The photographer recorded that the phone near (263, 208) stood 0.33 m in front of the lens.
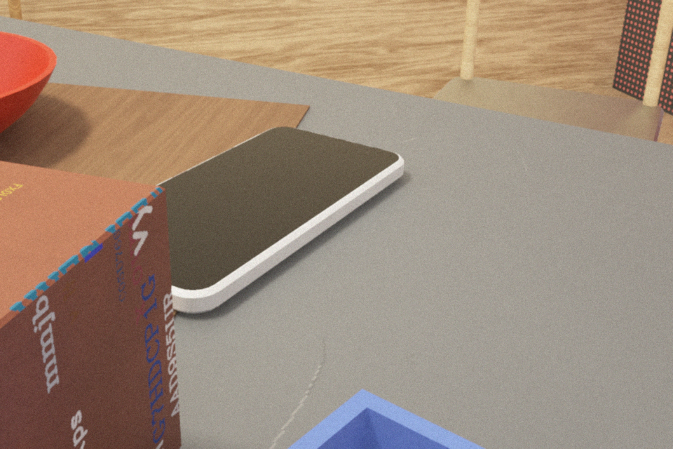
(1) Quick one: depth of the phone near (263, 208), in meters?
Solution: 0.33
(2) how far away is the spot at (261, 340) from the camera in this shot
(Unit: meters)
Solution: 0.269
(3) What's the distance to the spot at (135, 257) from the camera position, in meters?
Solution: 0.183
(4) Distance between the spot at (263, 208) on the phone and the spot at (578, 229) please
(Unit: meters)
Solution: 0.122
